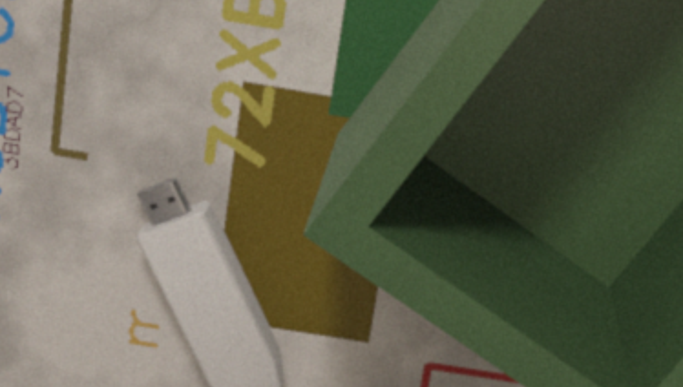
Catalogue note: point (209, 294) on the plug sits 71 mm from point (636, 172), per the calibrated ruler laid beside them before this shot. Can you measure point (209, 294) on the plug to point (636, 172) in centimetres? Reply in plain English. I get 7.1cm.
